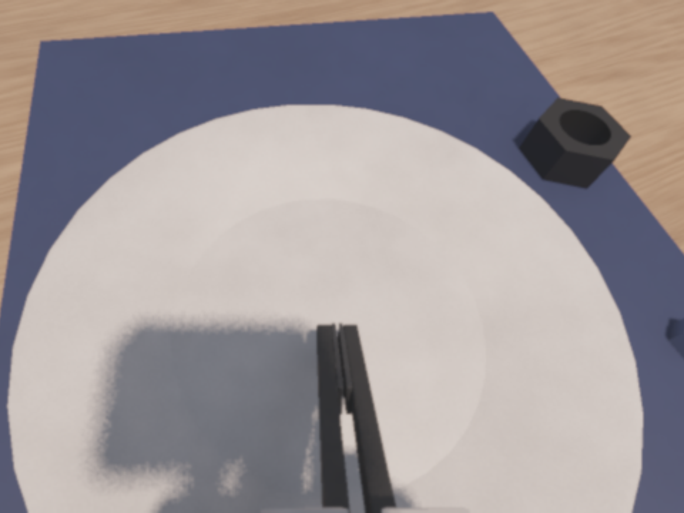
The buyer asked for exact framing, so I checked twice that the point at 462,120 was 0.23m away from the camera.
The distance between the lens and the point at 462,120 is 0.23m.
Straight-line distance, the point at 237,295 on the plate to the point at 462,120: 0.155m.
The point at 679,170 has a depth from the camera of 0.231m.
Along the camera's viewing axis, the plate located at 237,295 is 0.156m out.
